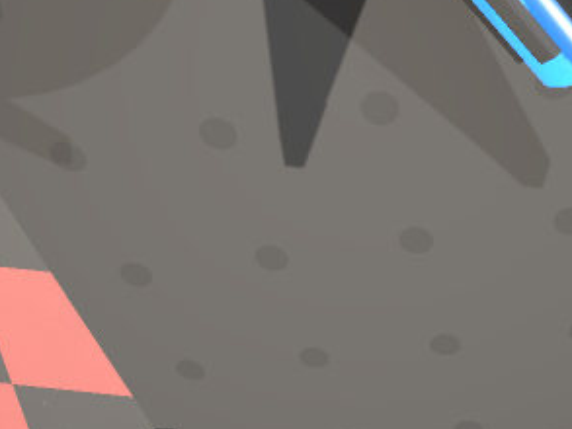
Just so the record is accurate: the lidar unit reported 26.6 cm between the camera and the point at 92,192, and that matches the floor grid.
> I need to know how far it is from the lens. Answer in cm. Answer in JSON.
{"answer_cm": 26.6}
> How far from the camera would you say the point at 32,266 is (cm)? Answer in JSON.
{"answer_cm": 29.4}
